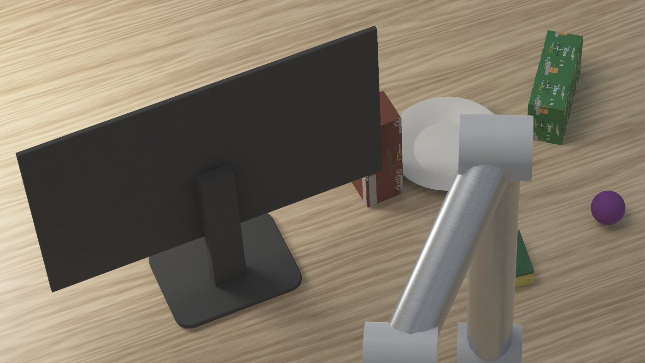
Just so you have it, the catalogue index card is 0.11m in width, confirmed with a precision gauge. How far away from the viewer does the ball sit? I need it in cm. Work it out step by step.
True size ≈ 5.6 cm
Edges: (590, 207), (625, 207)
Apparent size = 625 − 590 = 35 px
Focal length ≈ 2160 px
Distance = focal length × true size ÷ apparent size = 2160 × 5.6 ÷ 35 = 345.6 cm
